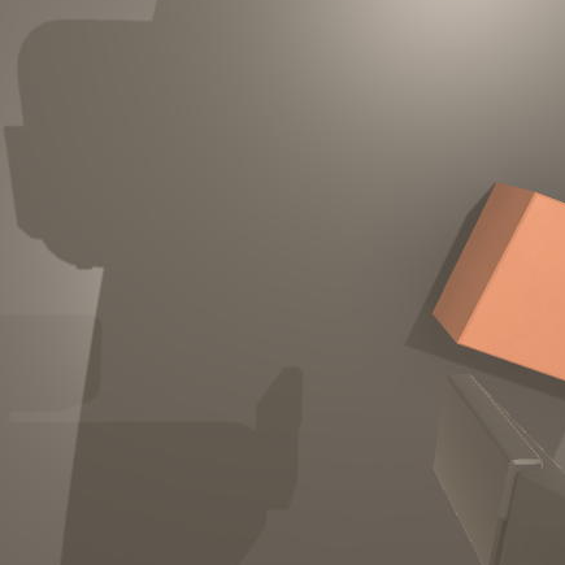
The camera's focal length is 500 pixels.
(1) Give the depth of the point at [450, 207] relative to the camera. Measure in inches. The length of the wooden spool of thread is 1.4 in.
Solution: about 7.1 in
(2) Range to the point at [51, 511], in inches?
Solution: about 8.6 in
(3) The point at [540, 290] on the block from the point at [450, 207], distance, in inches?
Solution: about 1.6 in
